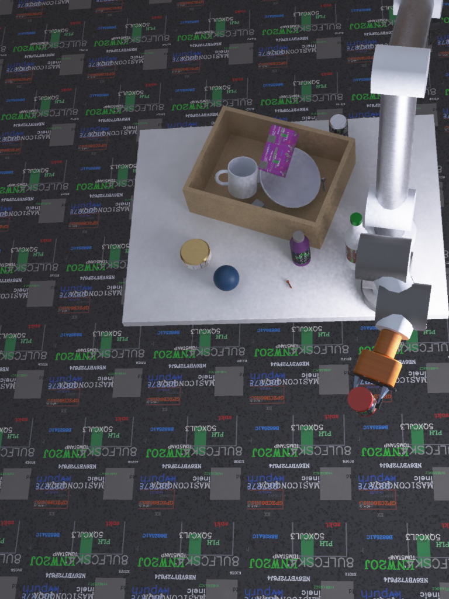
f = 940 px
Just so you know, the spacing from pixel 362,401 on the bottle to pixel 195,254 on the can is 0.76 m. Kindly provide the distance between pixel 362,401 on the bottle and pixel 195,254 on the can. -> 0.76 m.
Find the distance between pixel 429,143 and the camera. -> ~2.73 m.
